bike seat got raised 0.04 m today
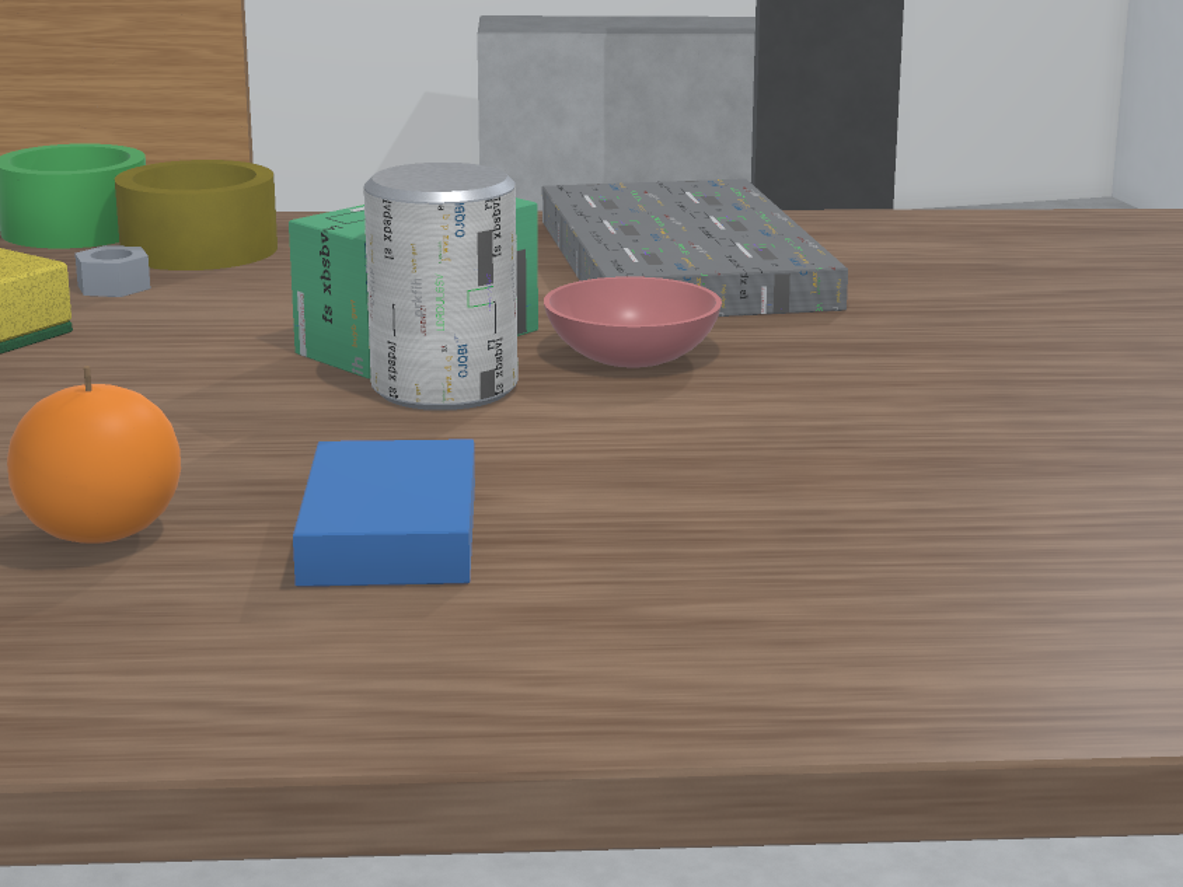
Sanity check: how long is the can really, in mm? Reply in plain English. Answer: That's around 123 mm.
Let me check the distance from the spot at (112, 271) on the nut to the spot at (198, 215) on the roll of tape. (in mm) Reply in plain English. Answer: 74 mm
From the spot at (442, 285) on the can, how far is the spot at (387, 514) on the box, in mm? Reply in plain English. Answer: I'd say 190 mm.
